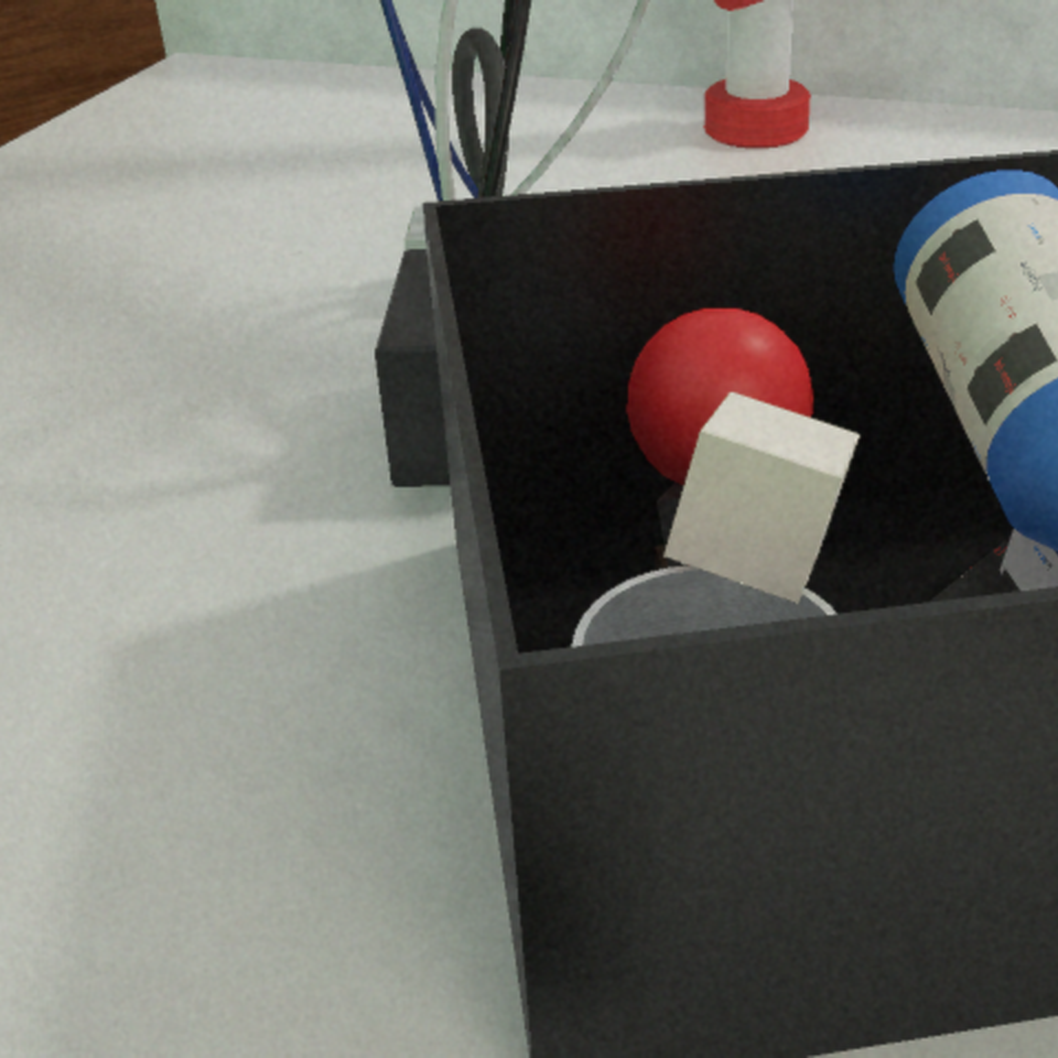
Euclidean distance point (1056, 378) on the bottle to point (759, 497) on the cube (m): 0.106
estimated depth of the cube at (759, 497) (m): 0.432
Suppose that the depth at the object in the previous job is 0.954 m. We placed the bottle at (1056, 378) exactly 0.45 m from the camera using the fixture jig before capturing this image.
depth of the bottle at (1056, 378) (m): 0.45
